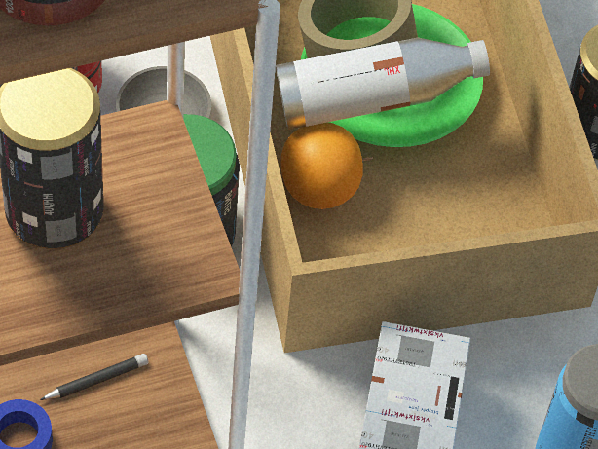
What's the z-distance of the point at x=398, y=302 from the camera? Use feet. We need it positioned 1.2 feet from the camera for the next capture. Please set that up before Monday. 5.5
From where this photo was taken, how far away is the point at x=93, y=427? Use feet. 5.4
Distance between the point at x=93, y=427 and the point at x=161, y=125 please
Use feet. 1
